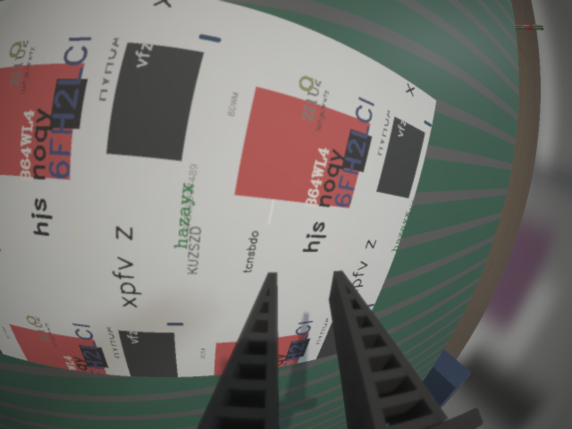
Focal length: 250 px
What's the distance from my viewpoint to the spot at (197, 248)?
Approximately 4.3 in
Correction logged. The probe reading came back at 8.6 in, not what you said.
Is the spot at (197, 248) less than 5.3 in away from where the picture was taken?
No
